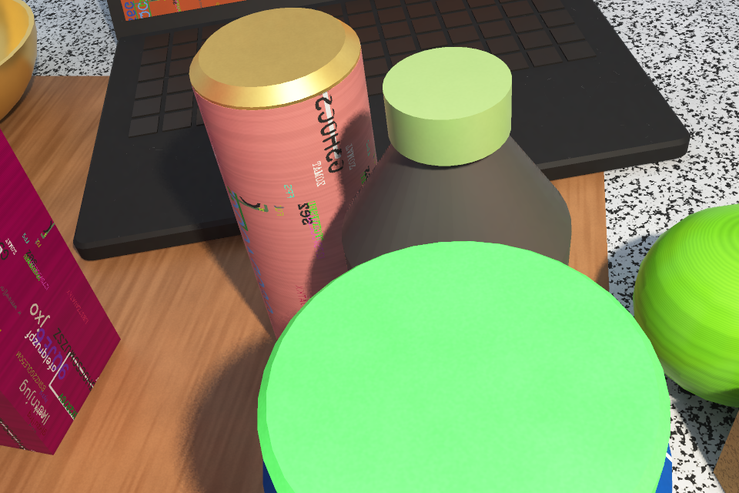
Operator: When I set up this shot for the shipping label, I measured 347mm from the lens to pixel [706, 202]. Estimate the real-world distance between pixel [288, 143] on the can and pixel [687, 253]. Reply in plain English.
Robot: 135mm
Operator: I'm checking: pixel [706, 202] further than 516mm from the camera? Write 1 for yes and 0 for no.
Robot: 0
